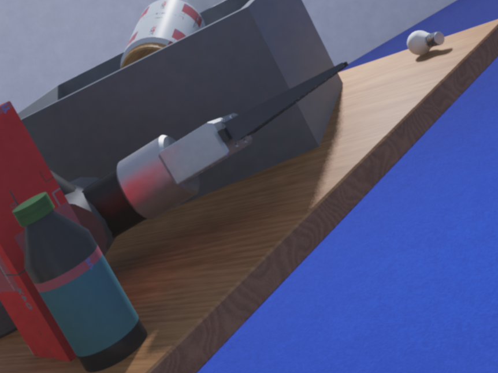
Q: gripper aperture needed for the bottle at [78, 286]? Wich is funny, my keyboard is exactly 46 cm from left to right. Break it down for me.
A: Depth ≈ 71.3 cm
Endpoints: (43, 298), (106, 261)
Size in the image = sqrt((106 - 43)^2 + (298 - 261)^2) = 73 px
Focal length ≈ 930 px
Actual size = depth * size in the image / focal length = 71.3 * 73 / 930 = 5.6 cm
